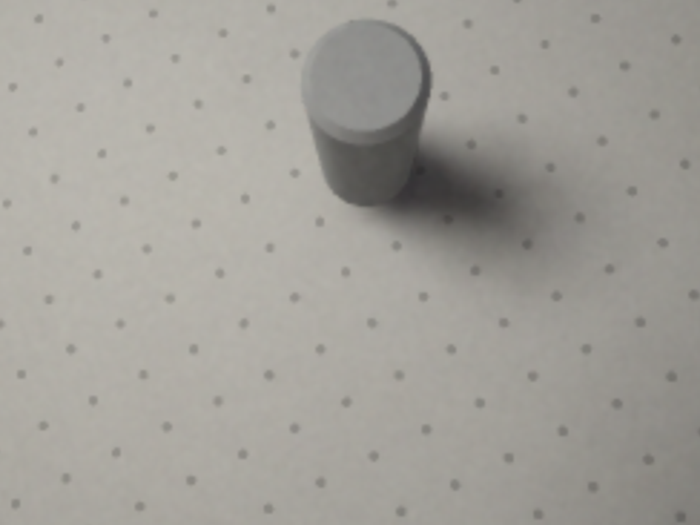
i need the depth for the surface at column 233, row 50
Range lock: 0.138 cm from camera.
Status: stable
I think there's been a mix-up: it looks like 0.138 metres, not 0.138 cm.
